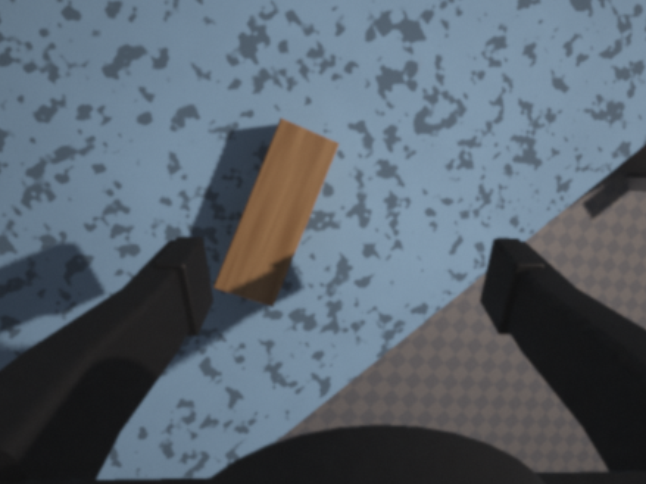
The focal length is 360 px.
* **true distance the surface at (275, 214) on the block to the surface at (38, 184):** 4 inches
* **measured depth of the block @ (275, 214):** 6 inches
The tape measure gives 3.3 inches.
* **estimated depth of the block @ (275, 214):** 3.3 inches
